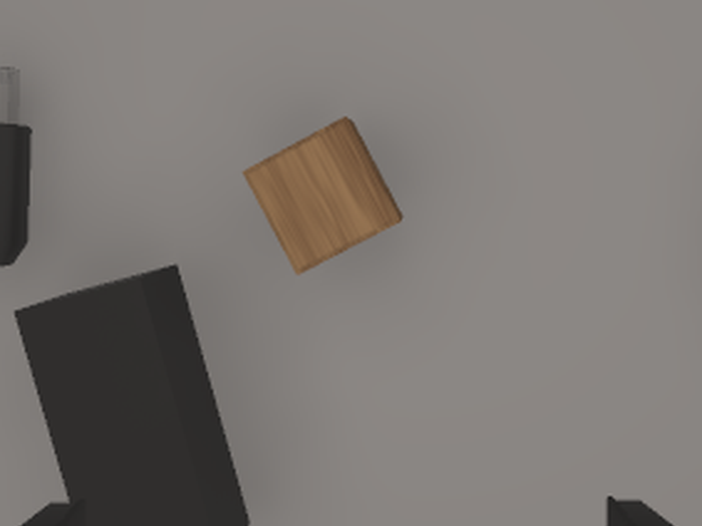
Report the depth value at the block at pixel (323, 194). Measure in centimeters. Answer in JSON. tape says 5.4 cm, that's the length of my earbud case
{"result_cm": 21}
